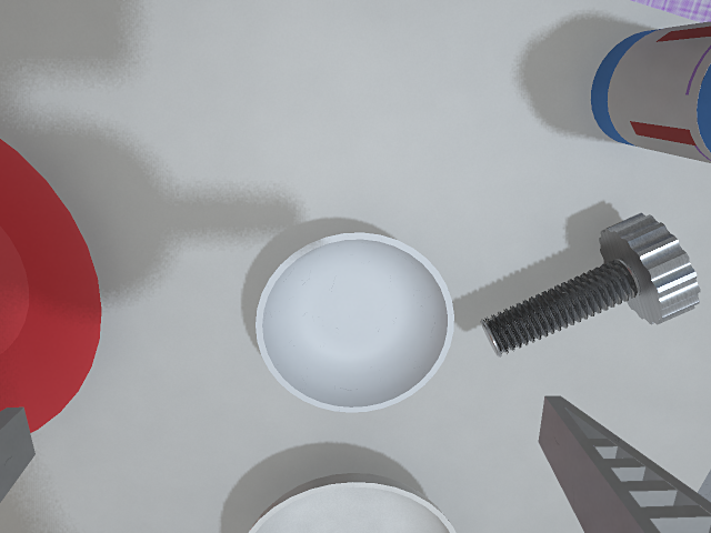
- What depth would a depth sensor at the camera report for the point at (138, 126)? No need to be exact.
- around 23 cm
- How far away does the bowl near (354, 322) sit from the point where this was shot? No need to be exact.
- around 26 cm
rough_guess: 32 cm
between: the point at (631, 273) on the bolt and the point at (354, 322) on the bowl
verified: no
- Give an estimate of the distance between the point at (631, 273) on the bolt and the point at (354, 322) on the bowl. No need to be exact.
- around 13 cm
